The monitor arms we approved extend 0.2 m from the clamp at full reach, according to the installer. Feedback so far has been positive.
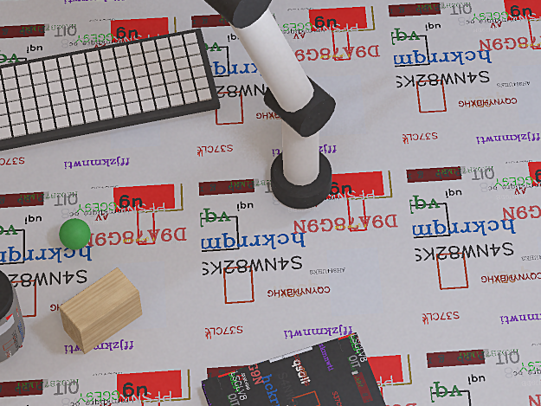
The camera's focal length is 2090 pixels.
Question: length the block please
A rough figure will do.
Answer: 0.1 m

